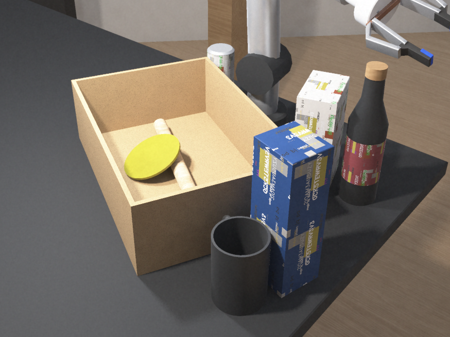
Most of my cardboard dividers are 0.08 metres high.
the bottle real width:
0.06 metres
